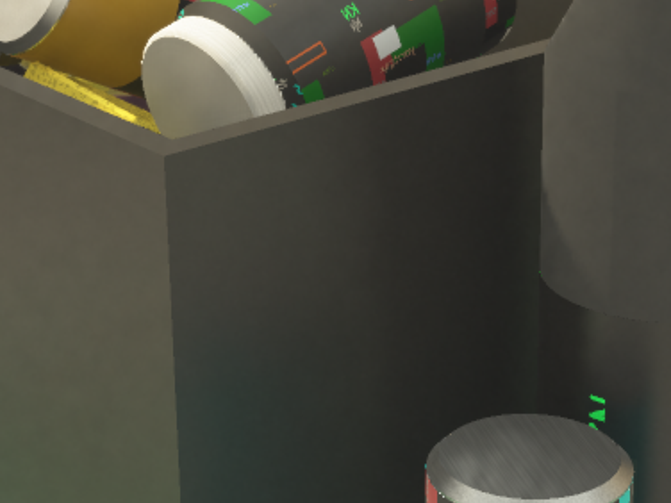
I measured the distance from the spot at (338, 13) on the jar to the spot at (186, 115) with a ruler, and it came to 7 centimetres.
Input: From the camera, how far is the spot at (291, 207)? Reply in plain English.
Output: That's 67 centimetres.
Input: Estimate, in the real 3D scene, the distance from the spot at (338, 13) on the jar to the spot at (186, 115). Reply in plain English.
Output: According to the information above, 7 centimetres.
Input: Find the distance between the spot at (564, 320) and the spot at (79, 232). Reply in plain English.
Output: Straight line: 17 centimetres.
